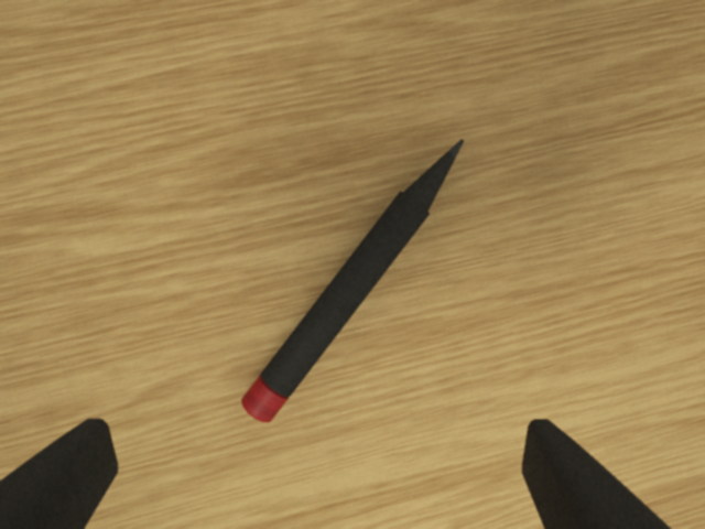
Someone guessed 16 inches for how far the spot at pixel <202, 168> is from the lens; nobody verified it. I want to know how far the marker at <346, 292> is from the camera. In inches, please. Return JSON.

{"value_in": 7.1}

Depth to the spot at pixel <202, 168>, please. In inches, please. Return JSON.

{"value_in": 7.2}

